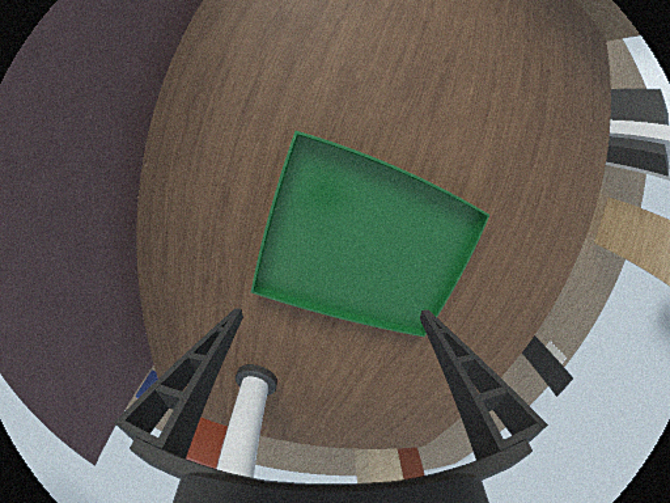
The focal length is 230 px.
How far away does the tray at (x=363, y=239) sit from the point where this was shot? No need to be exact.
0.32 m
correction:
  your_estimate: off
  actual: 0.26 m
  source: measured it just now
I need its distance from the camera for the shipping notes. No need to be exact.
0.26 m
